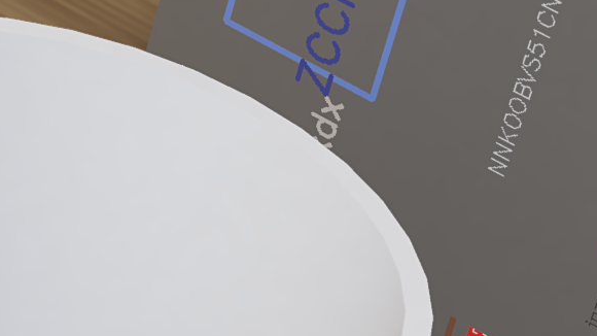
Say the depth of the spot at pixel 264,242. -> ~0.463 meters
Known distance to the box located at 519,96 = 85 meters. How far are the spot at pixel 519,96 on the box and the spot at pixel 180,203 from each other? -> ~0.047 meters
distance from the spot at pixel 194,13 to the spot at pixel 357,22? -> ~0.023 meters
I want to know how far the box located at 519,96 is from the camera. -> I think there's been a mix-up: it looks like 0.491 meters, not 85 meters.
